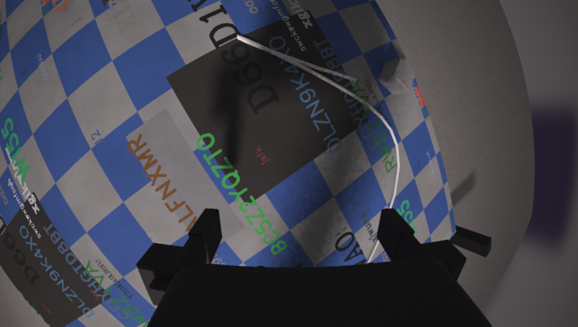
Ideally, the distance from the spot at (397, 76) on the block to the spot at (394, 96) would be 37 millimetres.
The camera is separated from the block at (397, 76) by 184 millimetres.
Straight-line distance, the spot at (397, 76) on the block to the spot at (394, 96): 34 millimetres.
